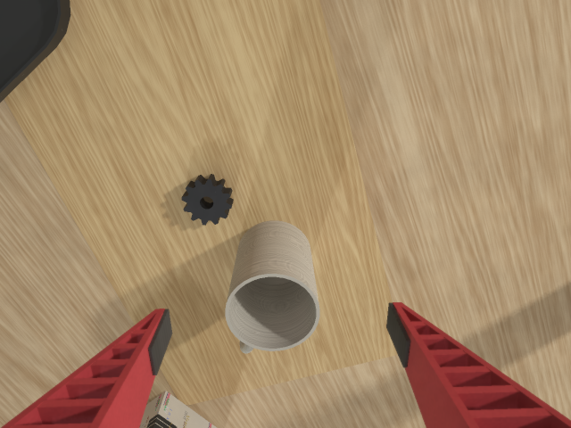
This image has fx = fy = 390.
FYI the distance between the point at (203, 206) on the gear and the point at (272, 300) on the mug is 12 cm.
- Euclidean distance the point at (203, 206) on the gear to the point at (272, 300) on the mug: 12 cm
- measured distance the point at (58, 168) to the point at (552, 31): 47 cm
